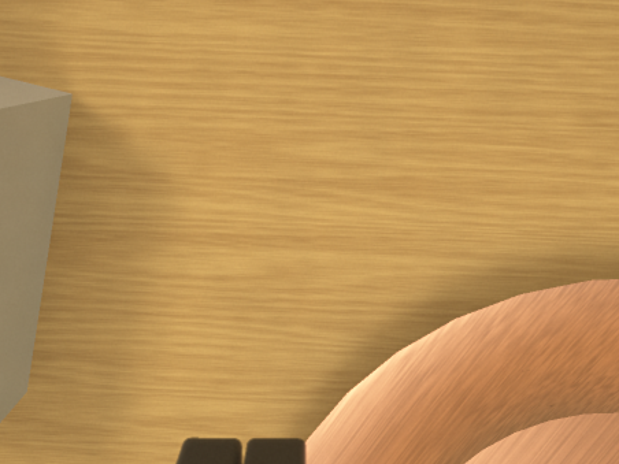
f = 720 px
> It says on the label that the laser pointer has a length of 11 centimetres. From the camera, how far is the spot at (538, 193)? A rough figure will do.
25 centimetres
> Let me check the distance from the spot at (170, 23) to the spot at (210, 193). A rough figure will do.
6 centimetres
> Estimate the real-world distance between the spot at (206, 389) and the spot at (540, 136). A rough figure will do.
15 centimetres
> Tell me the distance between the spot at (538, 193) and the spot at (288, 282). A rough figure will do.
9 centimetres
